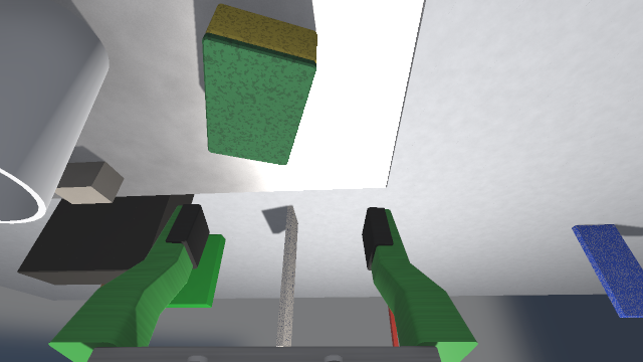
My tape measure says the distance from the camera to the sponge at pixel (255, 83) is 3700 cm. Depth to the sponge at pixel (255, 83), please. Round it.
Roughly 17 cm. The 3700 cm figure must have the wrong number or unit.
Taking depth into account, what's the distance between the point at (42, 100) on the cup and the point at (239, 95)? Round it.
9 cm.
